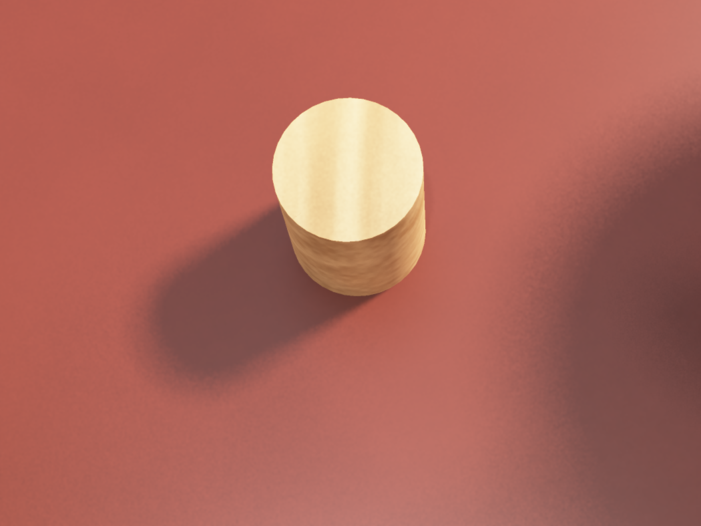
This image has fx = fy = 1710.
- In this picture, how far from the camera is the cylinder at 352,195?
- about 301 mm
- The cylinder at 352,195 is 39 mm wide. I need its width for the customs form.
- 39 mm
